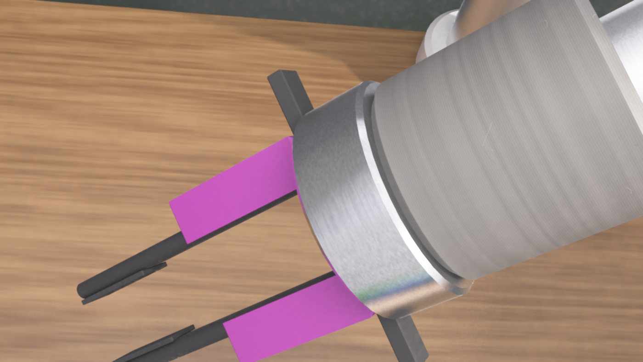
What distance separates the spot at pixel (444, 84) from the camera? Depth: 17.4 centimetres.
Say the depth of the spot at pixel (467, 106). Depth: 16.7 centimetres.
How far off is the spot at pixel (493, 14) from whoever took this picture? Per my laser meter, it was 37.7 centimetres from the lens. Based on your figure, 37.7 centimetres.
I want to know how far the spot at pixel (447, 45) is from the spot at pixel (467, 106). Straight line: 28.7 centimetres.
